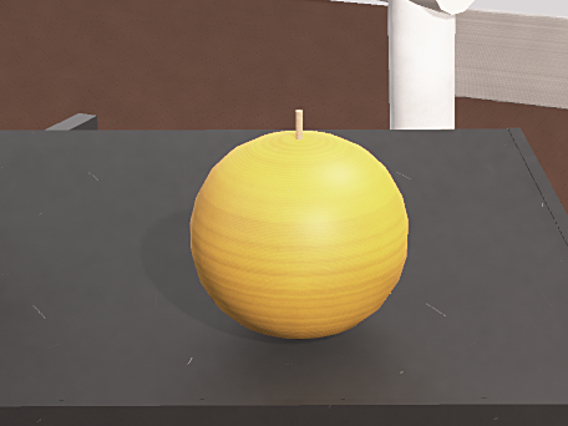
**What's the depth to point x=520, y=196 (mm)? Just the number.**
611

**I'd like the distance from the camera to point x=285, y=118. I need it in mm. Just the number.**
4008

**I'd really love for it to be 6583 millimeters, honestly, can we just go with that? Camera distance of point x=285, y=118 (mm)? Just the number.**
4008

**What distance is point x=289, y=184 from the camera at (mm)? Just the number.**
439

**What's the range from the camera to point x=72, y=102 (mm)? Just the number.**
4177

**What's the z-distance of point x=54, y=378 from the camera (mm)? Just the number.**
449

